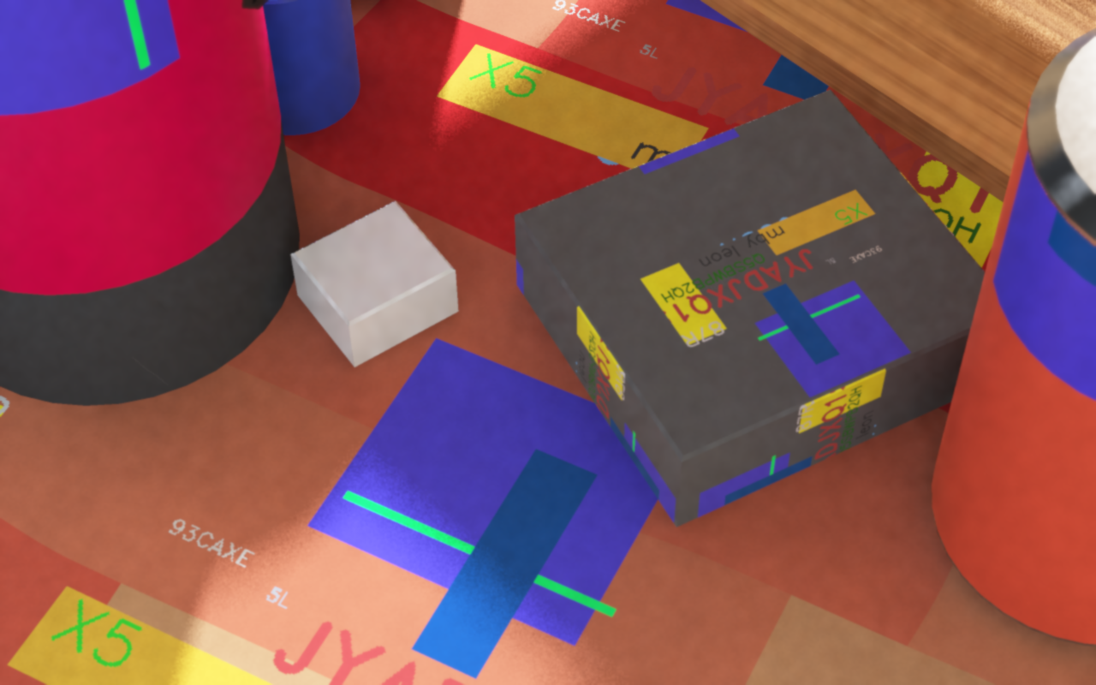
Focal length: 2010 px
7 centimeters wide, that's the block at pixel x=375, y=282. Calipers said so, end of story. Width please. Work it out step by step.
Physical span = 7.0 cm (from the question)
So the width is 7.0 cm.
